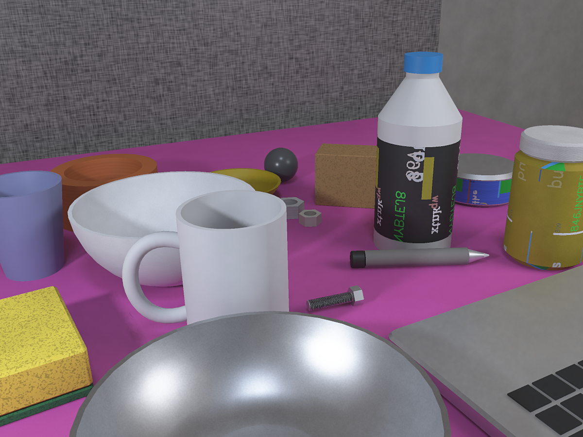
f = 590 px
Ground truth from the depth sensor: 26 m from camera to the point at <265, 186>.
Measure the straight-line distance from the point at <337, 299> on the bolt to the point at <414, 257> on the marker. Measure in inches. approx 3.5 inches
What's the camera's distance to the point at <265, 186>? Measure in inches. 26 m can't be right. It looks like about 25.8 inches.
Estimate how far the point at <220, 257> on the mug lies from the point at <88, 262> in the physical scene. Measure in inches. Approximately 8.5 inches.
